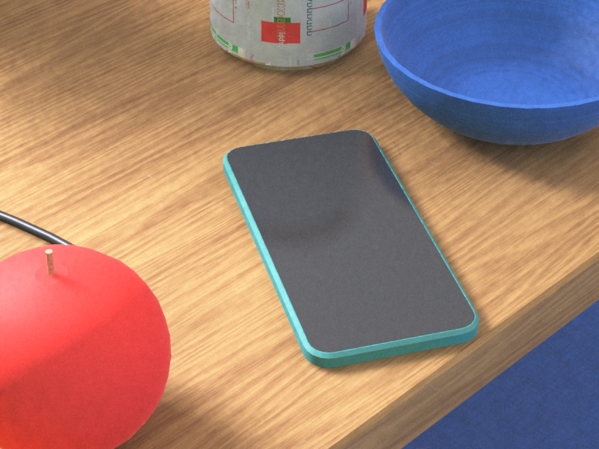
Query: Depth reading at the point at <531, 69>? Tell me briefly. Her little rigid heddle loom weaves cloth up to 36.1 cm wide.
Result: I'd say 82.5 cm.
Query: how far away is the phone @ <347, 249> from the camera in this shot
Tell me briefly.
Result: Estimated at 69.7 cm.
